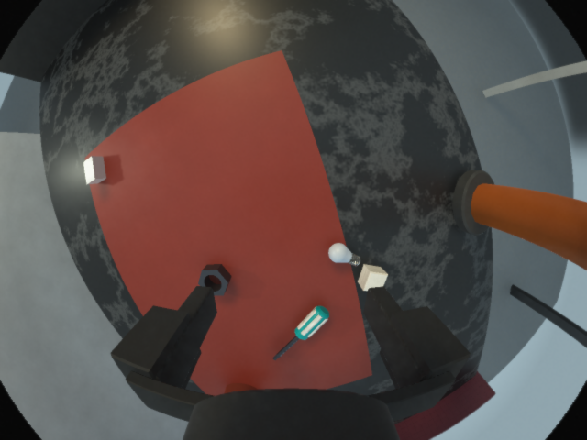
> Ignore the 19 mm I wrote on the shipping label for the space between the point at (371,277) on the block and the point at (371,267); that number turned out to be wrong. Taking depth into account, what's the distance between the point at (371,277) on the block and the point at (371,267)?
Roughly 17 mm
